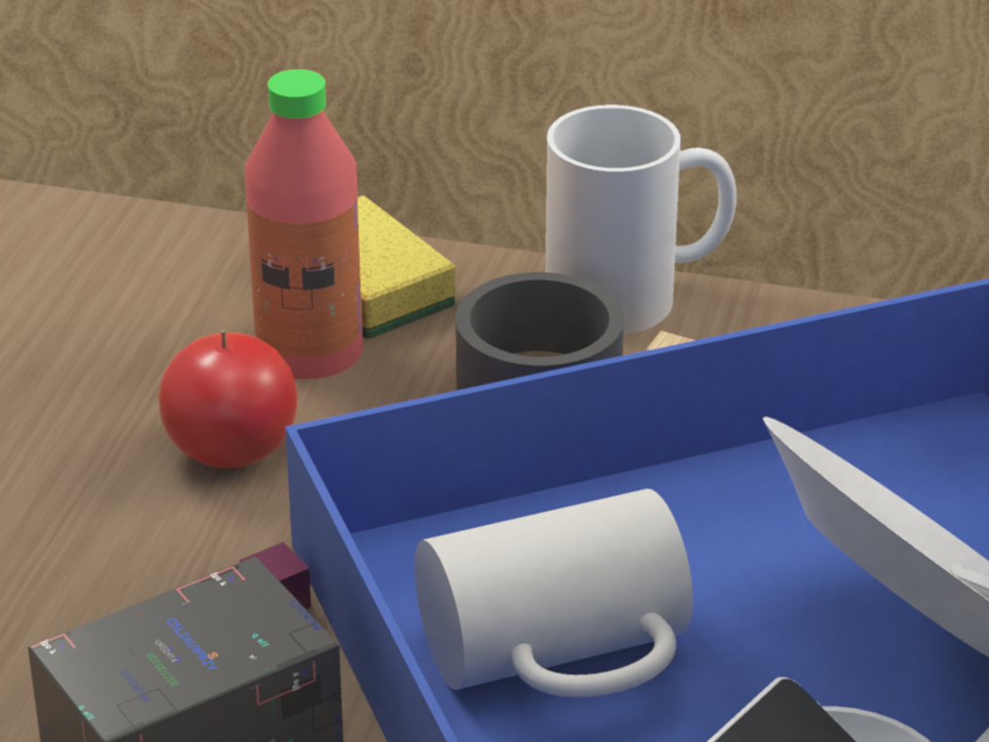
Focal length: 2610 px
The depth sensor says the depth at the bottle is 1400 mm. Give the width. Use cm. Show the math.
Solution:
Distance from the camera ≈ 140.0 cm (as stated)
Edge pixels: (248, 226), (358, 222)
Size in the image = √((358 - 248)² + (226 - 222)²) = 110 px
Real size = distance from the camera · size in the image / focal length = 140.0 · 110 / 2610 = 5.9 cm
